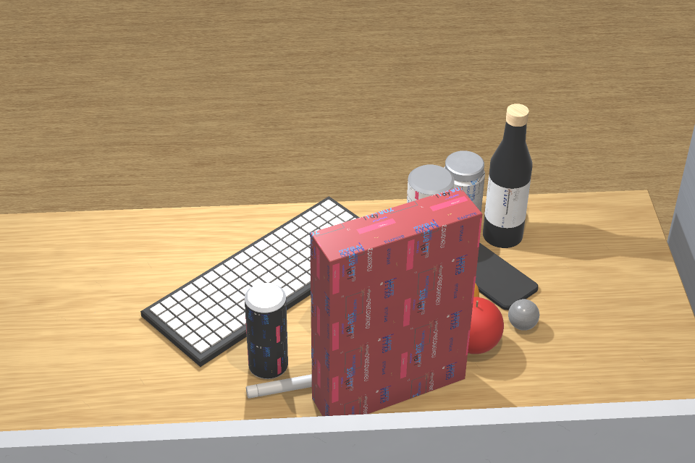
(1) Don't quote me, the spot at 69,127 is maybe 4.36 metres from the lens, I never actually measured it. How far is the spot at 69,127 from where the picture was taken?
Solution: About 3.31 metres from the camera.
